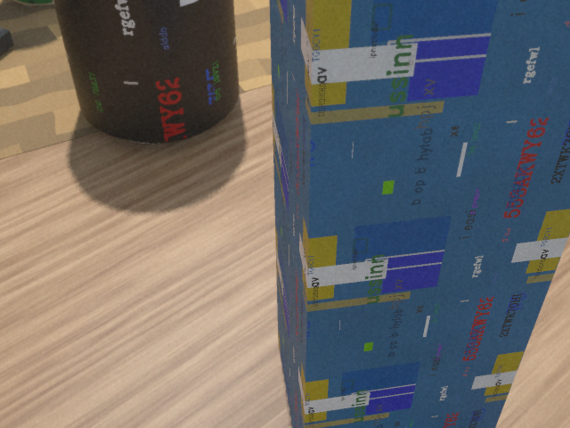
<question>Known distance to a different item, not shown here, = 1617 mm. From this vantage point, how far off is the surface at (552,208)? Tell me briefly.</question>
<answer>That's 171 mm.</answer>
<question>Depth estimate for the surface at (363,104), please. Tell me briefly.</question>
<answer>The surface at (363,104) sits about 142 mm away.</answer>
